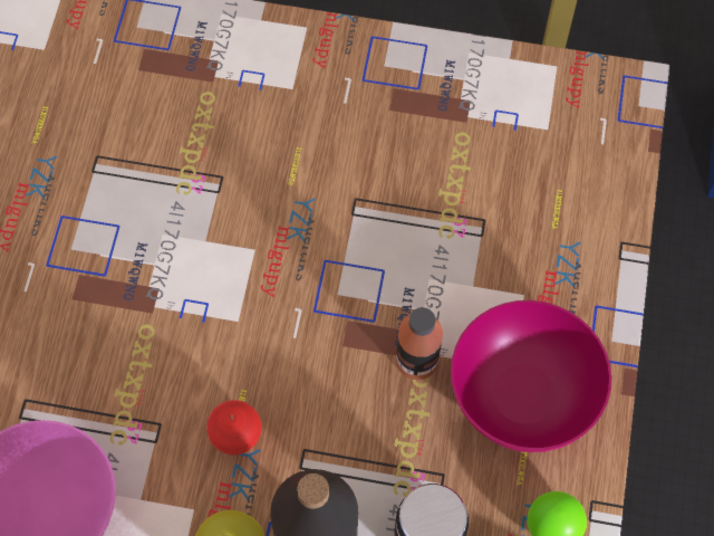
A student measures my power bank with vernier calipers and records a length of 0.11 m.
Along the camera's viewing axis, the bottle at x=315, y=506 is 1.39 m out.
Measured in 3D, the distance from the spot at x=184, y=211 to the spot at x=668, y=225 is 1.32 m.
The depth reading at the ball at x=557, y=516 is 1.63 m.
